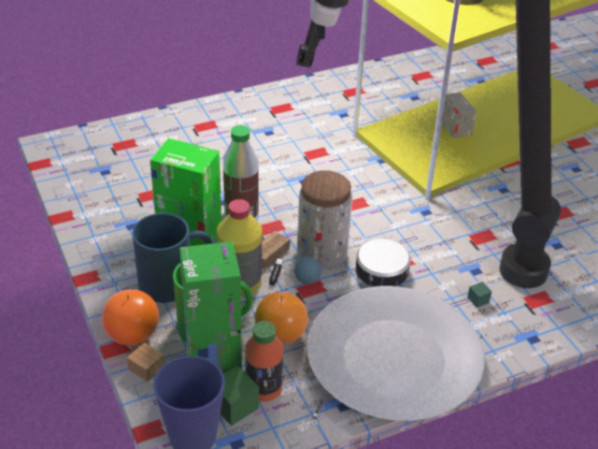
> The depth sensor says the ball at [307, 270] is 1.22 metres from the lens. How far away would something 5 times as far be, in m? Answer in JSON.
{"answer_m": 6.1}
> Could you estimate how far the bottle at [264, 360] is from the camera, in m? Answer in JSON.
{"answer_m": 1.05}
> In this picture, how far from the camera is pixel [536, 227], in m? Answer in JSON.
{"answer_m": 1.18}
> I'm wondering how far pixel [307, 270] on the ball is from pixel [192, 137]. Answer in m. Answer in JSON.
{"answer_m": 0.37}
